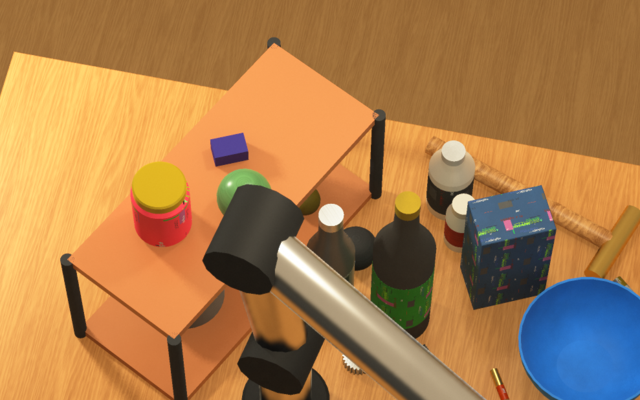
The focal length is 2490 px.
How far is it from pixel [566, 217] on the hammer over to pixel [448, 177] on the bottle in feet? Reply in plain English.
Between pixel [566, 217] on the hammer and pixel [448, 177] on the bottle, the distance is 0.6 ft.
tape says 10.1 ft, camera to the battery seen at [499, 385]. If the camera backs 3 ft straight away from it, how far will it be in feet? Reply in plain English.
That comes to 13.1 ft.
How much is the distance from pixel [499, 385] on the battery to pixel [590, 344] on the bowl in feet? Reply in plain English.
The straight-line distance between pixel [499, 385] on the battery and pixel [590, 344] on the bowl is 0.4 ft.
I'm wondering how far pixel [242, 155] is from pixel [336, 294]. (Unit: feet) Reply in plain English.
Measured in 3D, the distance from pixel [336, 294] to pixel [242, 155] is 1.2 ft.
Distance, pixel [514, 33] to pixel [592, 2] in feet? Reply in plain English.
The vector from pixel [514, 33] to pixel [592, 2] has a length of 0.5 ft.
